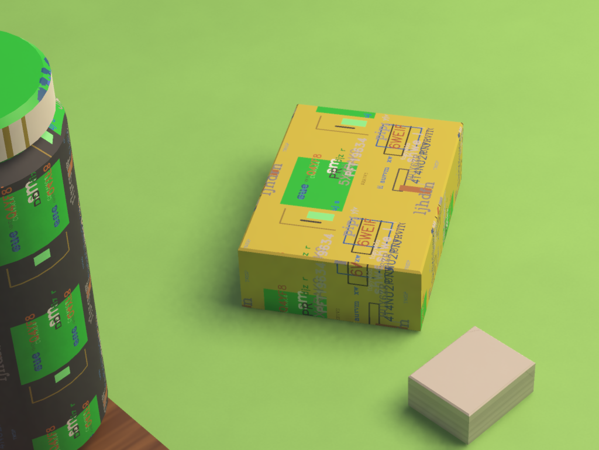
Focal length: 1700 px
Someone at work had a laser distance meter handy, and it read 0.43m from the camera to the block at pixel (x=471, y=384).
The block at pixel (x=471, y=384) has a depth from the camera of 0.43m.
